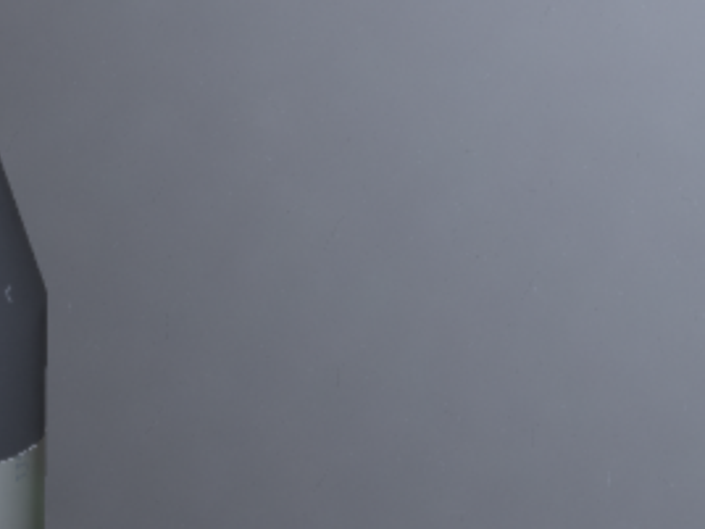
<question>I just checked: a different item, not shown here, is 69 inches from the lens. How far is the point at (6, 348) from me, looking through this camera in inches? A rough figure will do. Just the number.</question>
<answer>17</answer>
